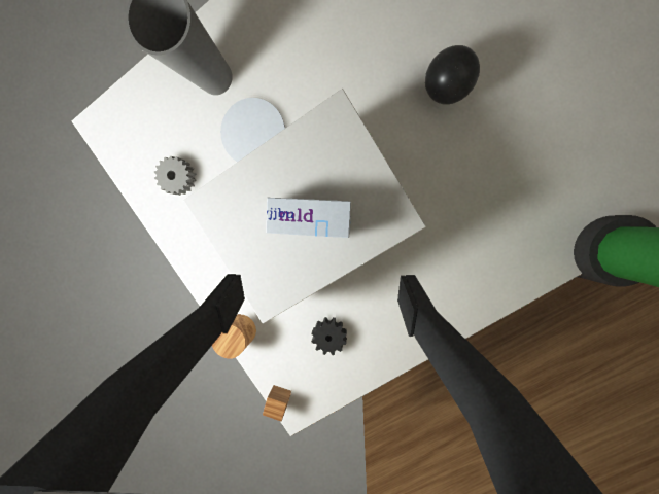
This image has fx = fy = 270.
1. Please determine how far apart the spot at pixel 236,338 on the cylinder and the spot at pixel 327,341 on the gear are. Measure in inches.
From the spot at pixel 236,338 on the cylinder to the spot at pixel 327,341 on the gear it is 5 in.
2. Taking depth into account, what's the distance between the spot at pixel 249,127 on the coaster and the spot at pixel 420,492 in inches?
In the real scene, the spot at pixel 249,127 on the coaster and the spot at pixel 420,492 are separated by 26.6 in, point to point.
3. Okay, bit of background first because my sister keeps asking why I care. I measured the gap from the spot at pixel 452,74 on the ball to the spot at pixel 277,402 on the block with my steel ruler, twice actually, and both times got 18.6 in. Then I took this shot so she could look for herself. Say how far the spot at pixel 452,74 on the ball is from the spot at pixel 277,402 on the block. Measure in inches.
A straight line from the spot at pixel 452,74 on the ball to the spot at pixel 277,402 on the block would be 18.6 in long.
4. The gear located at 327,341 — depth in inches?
The distance between the lens and the gear located at 327,341 is 15 in.
